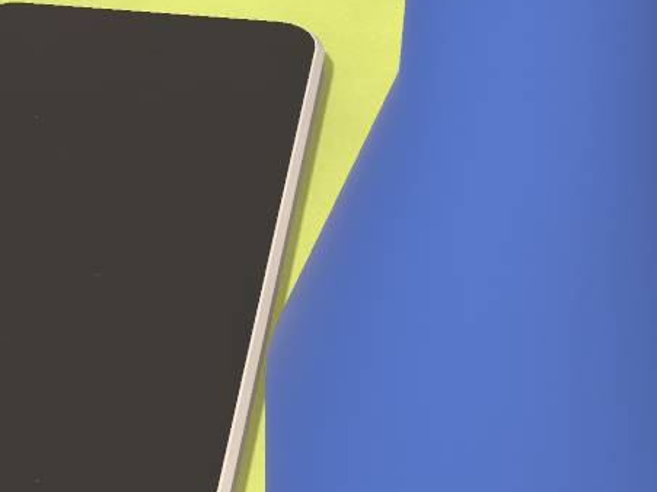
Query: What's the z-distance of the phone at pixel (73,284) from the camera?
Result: 22 in
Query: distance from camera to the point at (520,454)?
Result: 12.3 in
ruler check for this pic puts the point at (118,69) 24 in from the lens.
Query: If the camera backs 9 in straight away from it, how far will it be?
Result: 33 in
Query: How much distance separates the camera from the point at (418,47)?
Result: 11.9 in
